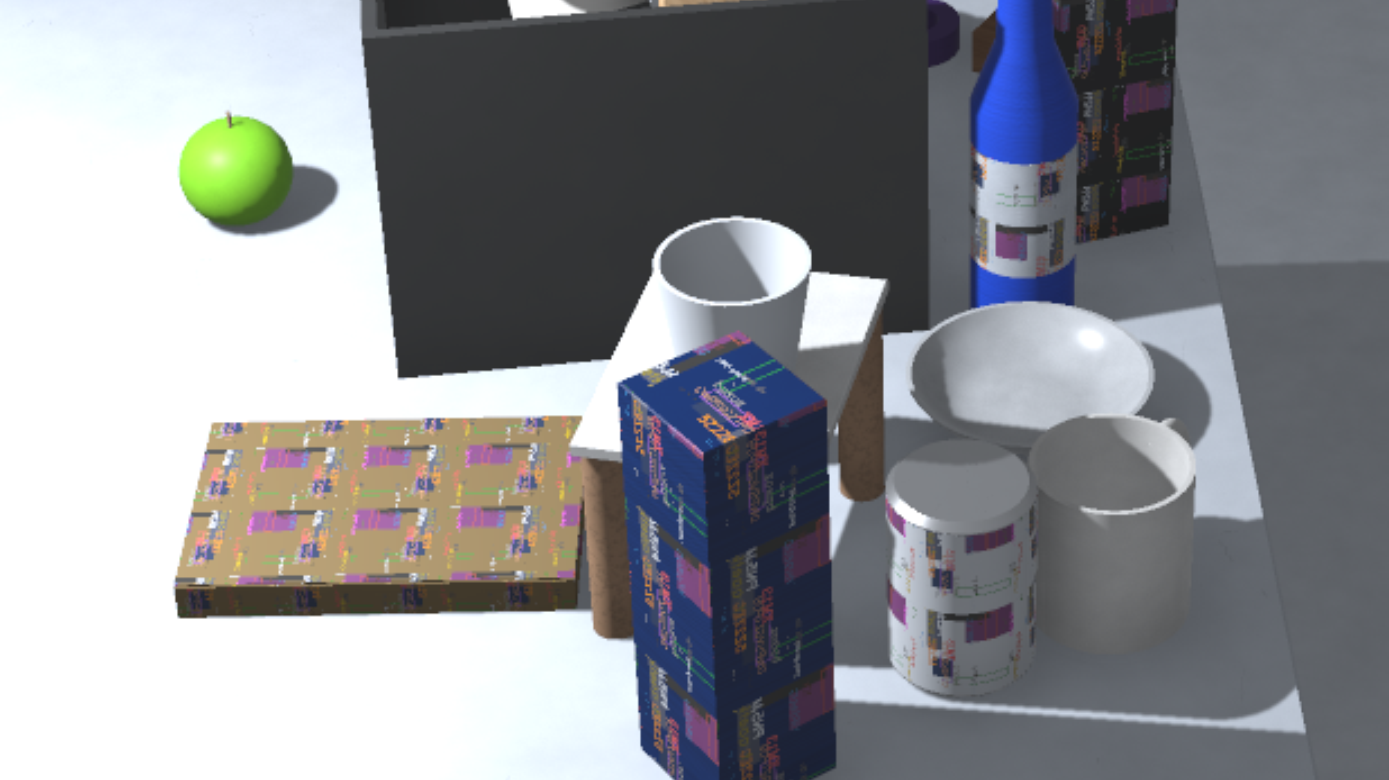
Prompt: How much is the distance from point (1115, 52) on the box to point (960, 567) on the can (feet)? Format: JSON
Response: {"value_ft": 1.4}

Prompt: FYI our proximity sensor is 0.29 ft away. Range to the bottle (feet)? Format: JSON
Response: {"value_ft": 6.4}

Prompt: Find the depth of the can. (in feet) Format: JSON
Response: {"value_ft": 5.6}

